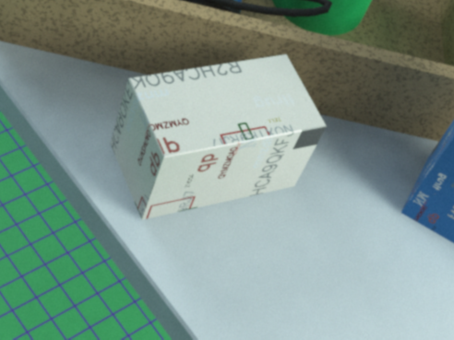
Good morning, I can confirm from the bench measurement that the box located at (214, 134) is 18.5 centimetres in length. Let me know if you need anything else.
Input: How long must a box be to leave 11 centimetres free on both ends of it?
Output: 40.5 centimetres
